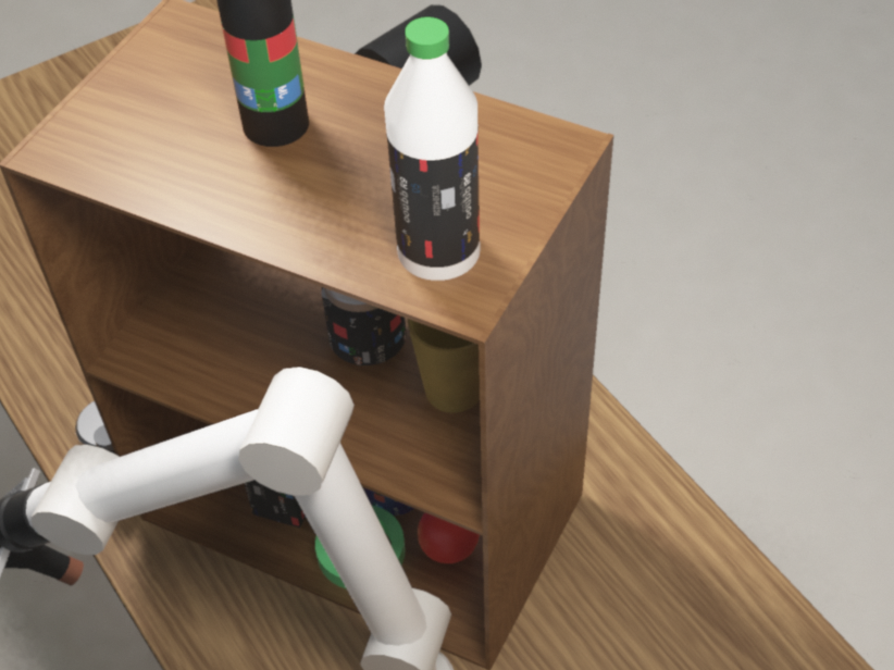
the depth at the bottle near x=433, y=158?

Roughly 99.1 centimeters

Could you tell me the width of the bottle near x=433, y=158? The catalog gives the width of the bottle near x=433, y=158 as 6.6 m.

That 6.6 m doesn't fit this picture. I'd estimate 6.6 centimeters.

